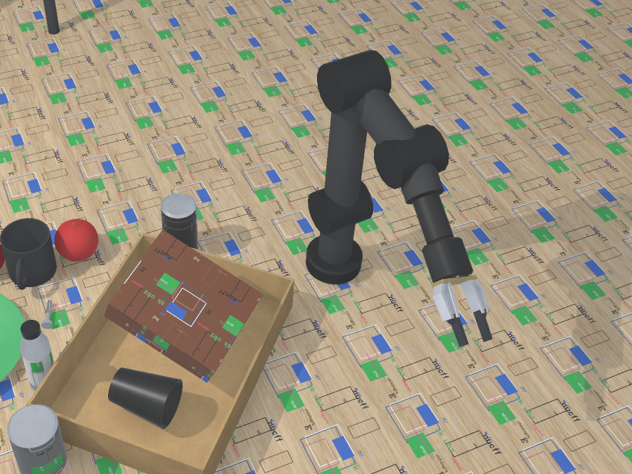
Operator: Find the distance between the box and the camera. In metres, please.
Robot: 1.44 m
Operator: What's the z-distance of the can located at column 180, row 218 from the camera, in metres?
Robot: 1.62 m
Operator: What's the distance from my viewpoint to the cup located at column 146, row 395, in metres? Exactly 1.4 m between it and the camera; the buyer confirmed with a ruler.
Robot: 1.4 m
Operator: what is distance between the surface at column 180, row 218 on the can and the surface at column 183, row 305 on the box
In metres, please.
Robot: 0.23 m
